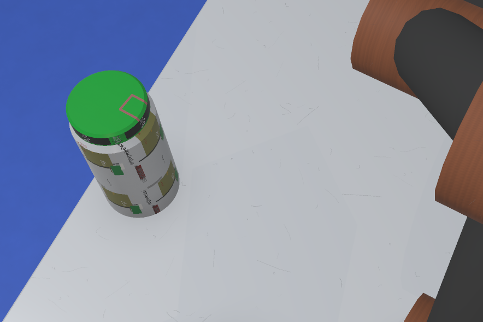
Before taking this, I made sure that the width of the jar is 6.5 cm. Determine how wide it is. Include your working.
Physical span ≈ 6.5 cm, as given
There's nothing to calculate: the width is 6.5 cm.
